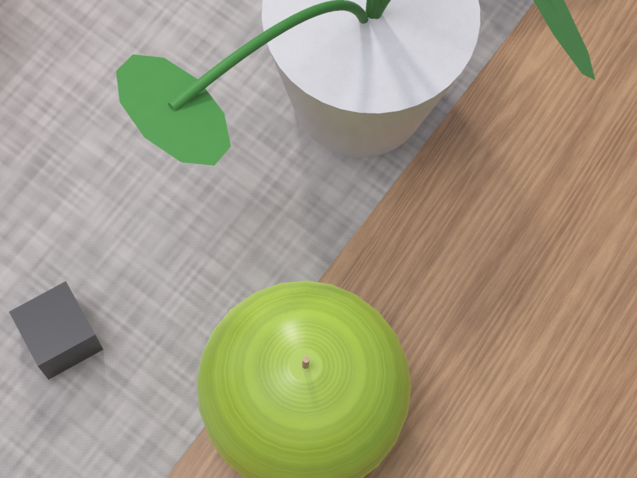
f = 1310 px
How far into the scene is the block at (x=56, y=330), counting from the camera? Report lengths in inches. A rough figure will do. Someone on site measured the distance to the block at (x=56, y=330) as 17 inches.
17 inches.
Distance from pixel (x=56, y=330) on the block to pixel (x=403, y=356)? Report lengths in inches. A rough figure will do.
About 5 inches.
